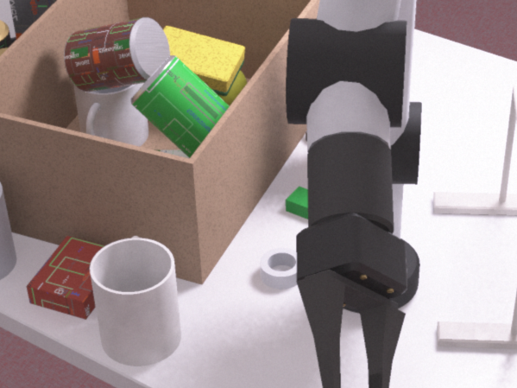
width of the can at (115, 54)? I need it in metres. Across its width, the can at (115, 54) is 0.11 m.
0.11 m.

